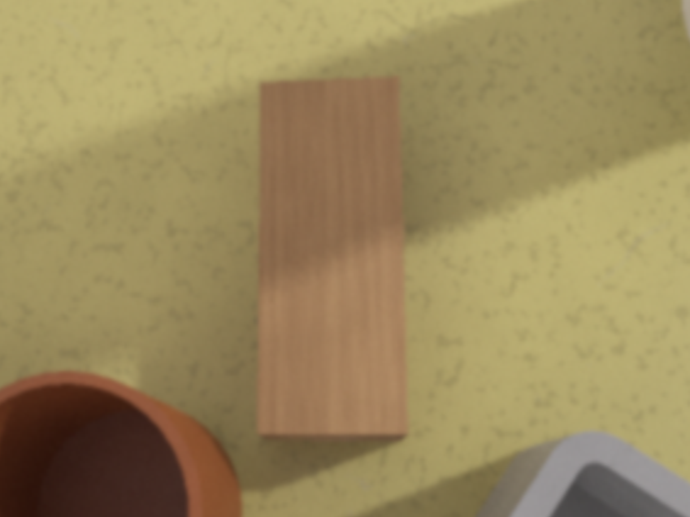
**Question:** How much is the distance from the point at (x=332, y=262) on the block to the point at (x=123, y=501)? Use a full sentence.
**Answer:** The distance from the point at (x=332, y=262) on the block to the point at (x=123, y=501) is 9.9 cm.

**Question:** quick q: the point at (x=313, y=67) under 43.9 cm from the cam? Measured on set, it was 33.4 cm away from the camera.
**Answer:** yes

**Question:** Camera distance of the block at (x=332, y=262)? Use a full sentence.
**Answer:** Seen from the camera, the block at (x=332, y=262) lies at a depth of 28.1 cm.

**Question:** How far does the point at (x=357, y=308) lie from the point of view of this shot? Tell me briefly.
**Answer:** The point at (x=357, y=308) is at a depth of 27.7 cm.

